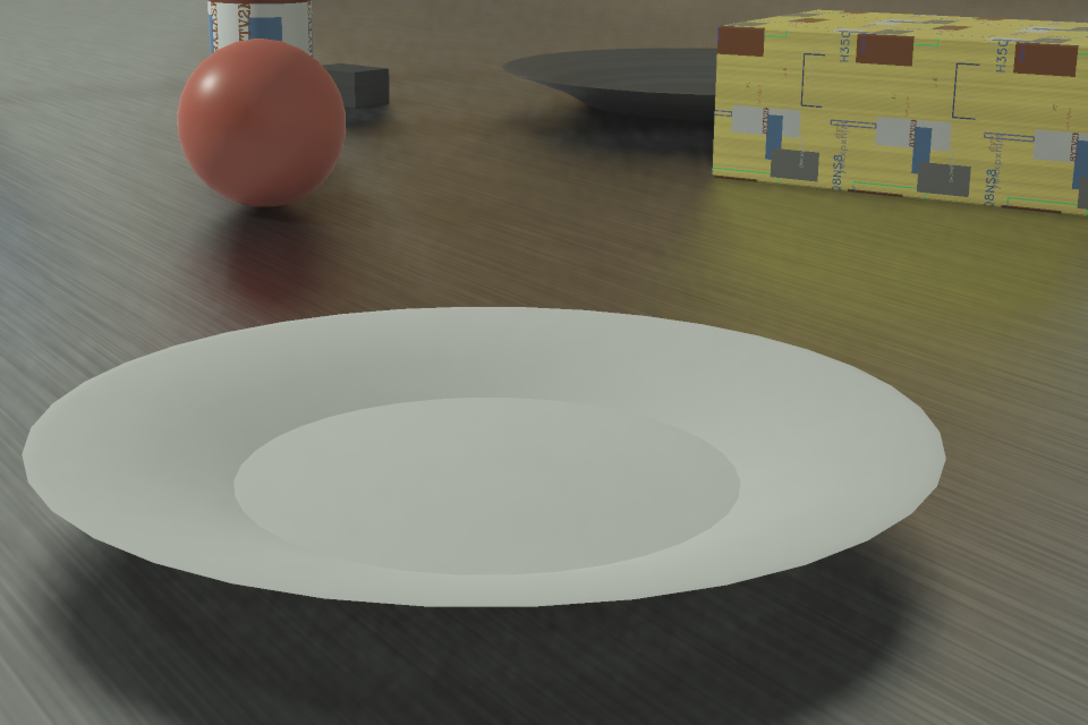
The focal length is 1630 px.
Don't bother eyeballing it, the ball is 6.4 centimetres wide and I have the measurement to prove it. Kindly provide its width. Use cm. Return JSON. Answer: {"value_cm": 6.4}
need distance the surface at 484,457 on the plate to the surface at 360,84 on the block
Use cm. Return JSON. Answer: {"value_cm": 61.7}
